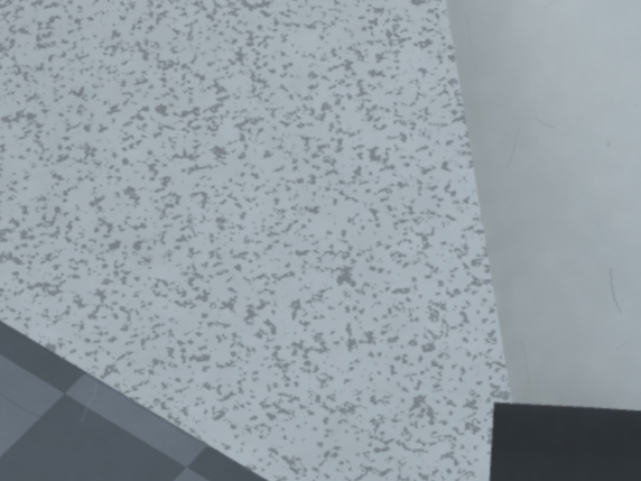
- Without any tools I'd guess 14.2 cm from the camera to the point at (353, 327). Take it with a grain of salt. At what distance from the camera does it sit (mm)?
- 1543 mm.
